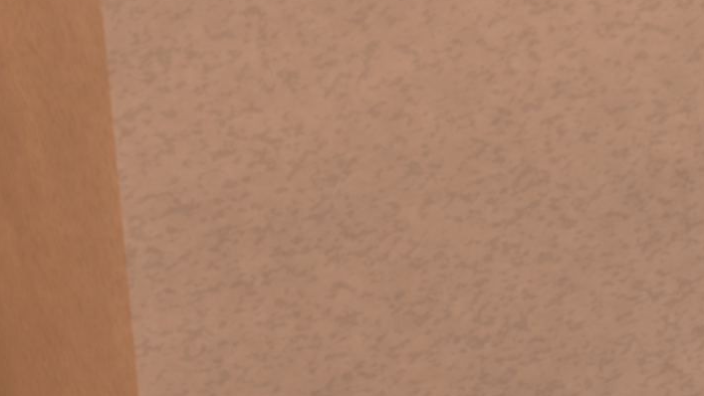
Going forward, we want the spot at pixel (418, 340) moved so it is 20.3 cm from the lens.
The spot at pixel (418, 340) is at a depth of 35.4 cm.
